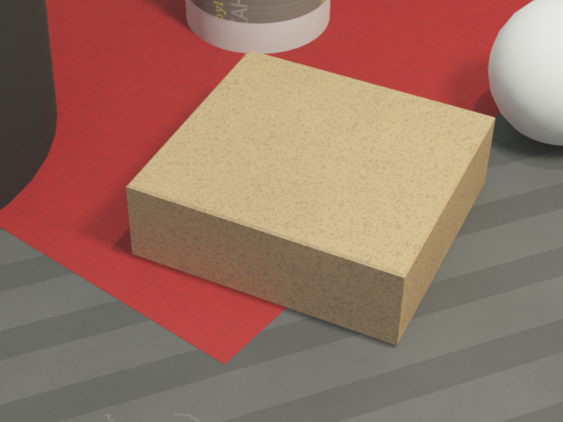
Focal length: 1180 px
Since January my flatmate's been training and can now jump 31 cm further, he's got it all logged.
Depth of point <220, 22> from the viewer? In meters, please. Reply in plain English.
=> That's 0.494 meters.
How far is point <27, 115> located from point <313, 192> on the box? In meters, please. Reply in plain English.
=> Roughly 0.11 meters.
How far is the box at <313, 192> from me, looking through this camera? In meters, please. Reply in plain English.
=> I'd estimate 0.382 meters.
